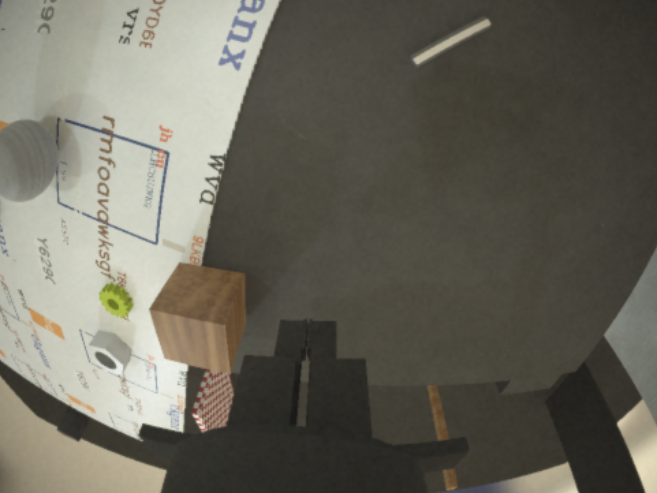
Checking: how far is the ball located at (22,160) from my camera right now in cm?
9.2 cm

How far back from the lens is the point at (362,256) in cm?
15.6 cm

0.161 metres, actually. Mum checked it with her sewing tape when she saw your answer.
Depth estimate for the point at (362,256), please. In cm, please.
16.1 cm

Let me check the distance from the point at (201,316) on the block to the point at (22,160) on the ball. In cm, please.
11.9 cm

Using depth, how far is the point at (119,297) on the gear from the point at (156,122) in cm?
11.6 cm

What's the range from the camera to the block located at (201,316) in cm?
13.5 cm

